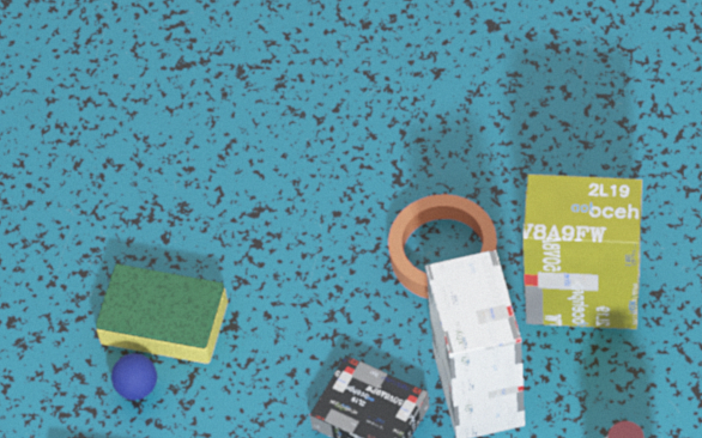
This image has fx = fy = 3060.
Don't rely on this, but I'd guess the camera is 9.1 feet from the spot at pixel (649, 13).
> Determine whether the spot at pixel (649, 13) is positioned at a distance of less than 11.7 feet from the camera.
yes
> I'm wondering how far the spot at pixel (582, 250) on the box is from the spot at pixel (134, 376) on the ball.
about 1.4 feet
